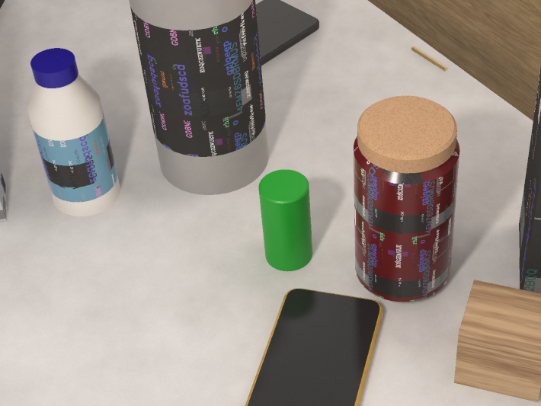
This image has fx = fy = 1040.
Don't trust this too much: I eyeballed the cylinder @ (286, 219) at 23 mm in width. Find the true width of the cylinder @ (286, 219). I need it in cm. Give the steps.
Depth ~ 72.7 cm
Opposite edges: (262, 221), (310, 218)
Span in the image = sqrt((310 - 262)**2 + (221 - 218)**2) = 48 px
Actual span = depth * span in the image / focal length = 72.7 * 48 / 1040 = 3.4 cm
